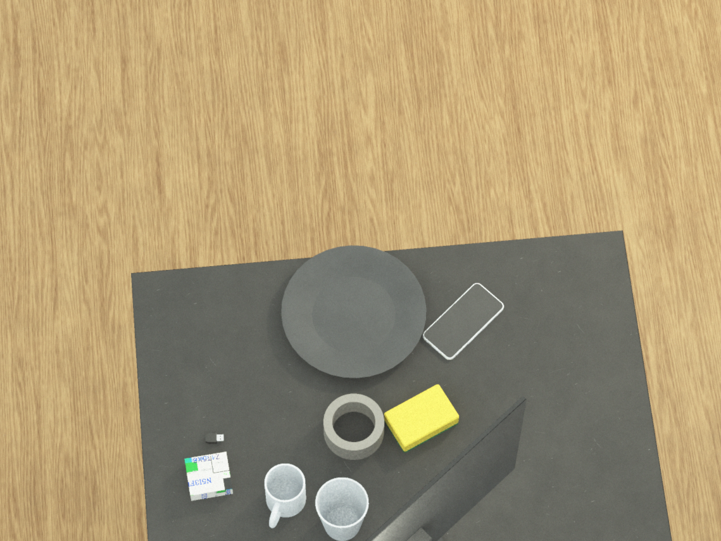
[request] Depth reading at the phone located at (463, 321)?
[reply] 4.37 meters
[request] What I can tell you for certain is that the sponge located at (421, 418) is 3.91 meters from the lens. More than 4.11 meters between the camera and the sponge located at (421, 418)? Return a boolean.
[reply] false
